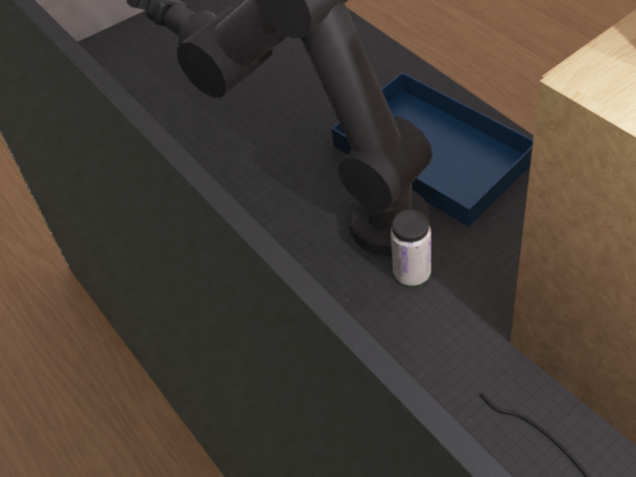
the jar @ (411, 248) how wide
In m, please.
0.06 metres.
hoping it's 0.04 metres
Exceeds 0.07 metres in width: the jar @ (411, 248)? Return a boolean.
False
